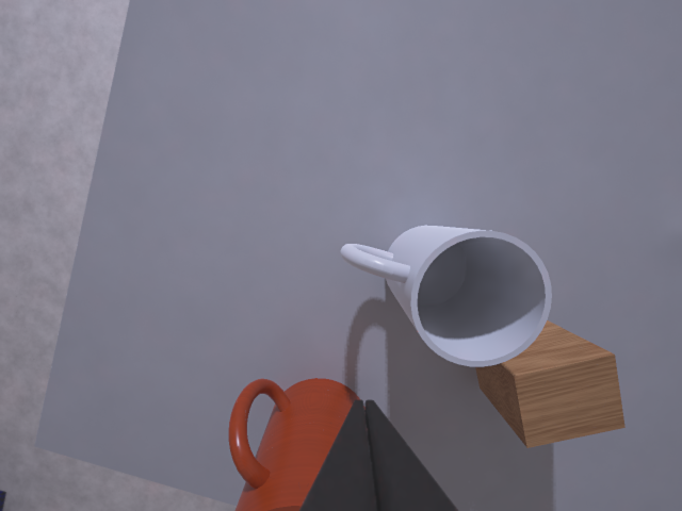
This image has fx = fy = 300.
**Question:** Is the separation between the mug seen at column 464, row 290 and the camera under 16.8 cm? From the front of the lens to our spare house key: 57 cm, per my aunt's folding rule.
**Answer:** no

